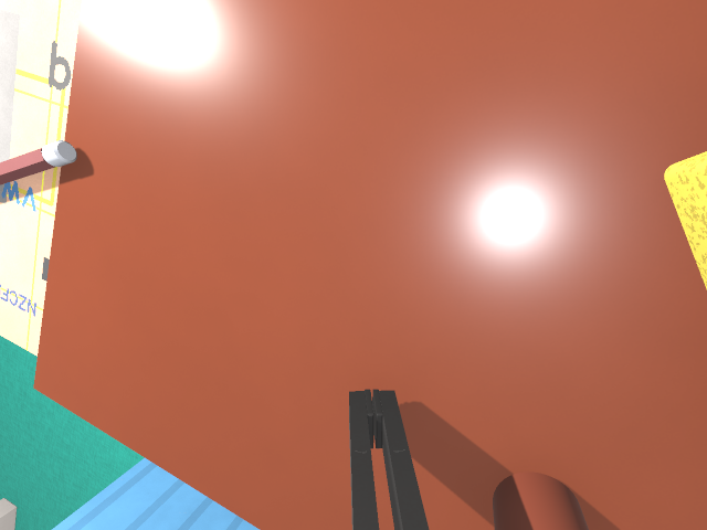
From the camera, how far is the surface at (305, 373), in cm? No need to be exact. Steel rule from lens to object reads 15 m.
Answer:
Roughly 15 cm. The 15 m figure must have the wrong number or unit.
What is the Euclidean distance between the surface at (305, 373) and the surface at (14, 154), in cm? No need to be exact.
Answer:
Roughly 18 cm.
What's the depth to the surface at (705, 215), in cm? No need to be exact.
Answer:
That's 9 cm.
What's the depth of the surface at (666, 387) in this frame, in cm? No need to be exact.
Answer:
It's roughly 12 cm from the lens.
